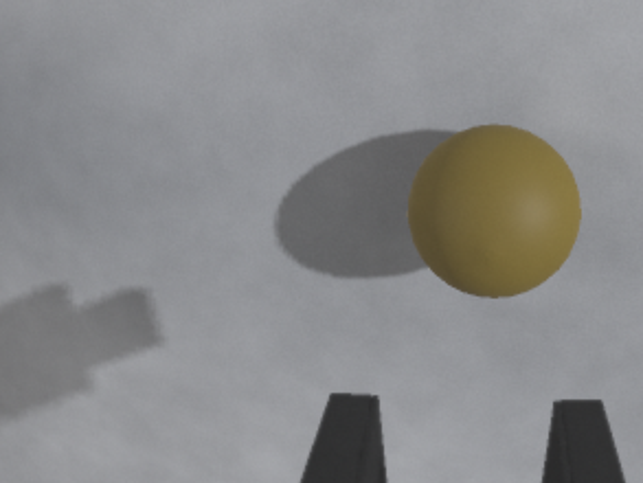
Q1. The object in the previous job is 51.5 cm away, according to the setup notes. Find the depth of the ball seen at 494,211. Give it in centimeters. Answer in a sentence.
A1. The ball seen at 494,211 sits 13.3 cm from the camera.

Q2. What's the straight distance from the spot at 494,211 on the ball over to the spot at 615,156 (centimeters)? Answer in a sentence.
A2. As the crow flies, the spot at 494,211 on the ball to the spot at 615,156 is 5.2 cm.

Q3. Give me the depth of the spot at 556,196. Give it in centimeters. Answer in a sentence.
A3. Along the camera's viewing axis, the spot at 556,196 is 13.5 cm out.

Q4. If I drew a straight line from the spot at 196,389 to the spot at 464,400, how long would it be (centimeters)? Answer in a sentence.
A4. The vector from the spot at 196,389 to the spot at 464,400 has a length of 10.4 cm.

